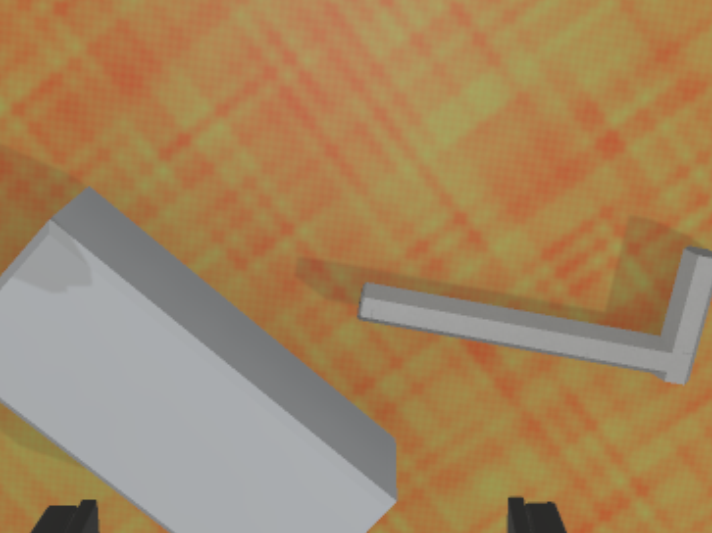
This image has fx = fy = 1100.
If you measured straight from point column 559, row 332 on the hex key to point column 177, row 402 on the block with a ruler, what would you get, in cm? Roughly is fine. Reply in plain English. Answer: A string stretched from point column 559, row 332 on the hex key to point column 177, row 402 on the block would measure 6 cm.
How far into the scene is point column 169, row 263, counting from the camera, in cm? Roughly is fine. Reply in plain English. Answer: Along the camera's viewing axis, point column 169, row 263 is 17 cm out.
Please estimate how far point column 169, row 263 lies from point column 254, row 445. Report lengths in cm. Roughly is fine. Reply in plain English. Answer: Taking depth into account, point column 169, row 263 and point column 254, row 445 are 3 cm apart.
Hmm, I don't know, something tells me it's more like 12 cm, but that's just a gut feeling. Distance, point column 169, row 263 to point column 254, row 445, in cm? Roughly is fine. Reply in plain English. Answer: Taking depth into account, point column 169, row 263 and point column 254, row 445 are 3 cm apart.
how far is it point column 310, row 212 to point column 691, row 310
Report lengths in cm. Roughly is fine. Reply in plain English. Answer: The Euclidean distance from point column 310, row 212 to point column 691, row 310 measures 6 cm.
